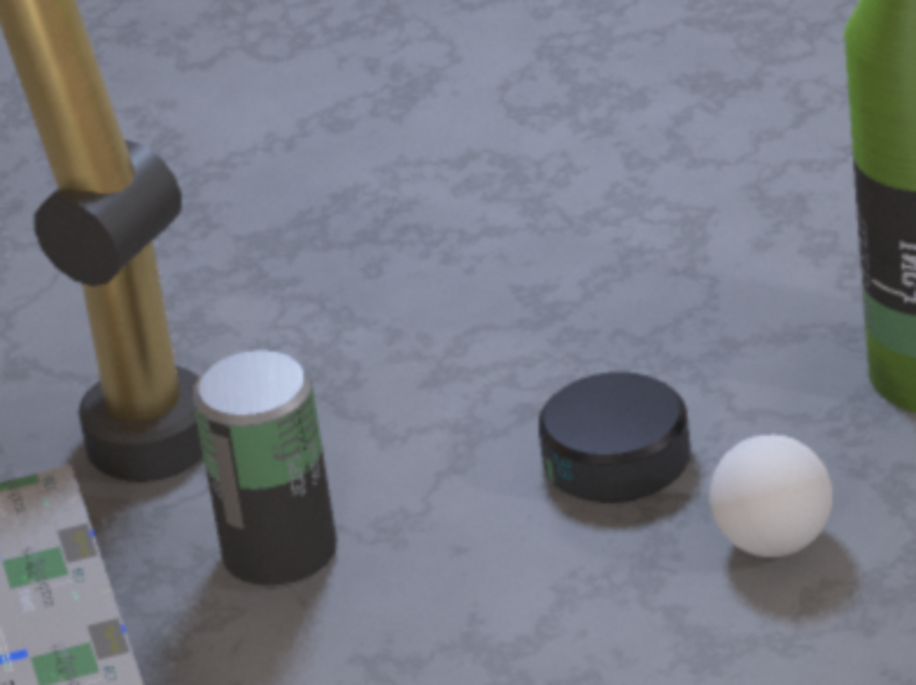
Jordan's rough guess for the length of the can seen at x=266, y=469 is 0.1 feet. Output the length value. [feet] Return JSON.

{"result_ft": 0.4}

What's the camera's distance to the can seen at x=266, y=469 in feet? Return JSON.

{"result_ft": 7.8}

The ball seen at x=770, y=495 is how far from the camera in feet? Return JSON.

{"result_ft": 7.7}

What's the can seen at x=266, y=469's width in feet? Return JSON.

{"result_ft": 0.2}

